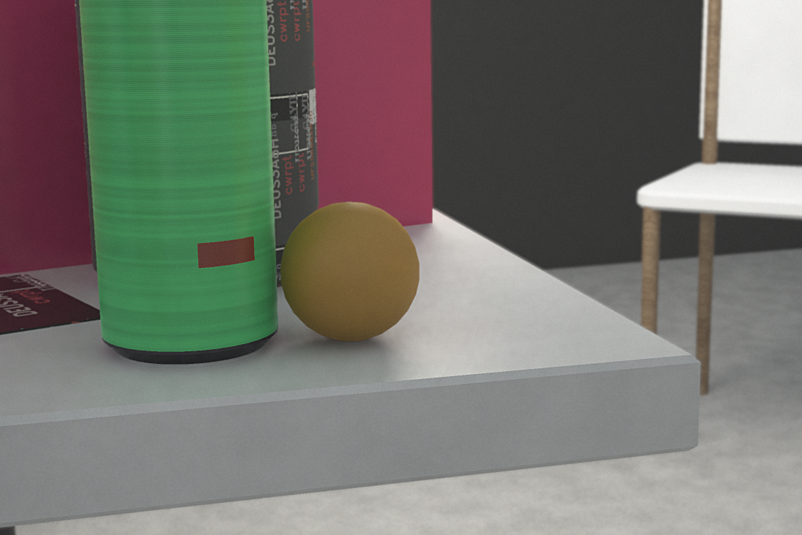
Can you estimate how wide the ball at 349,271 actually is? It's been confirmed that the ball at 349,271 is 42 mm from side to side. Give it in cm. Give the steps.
Real size ≈ 4.2 cm (given)
Answer: 4.2 cm
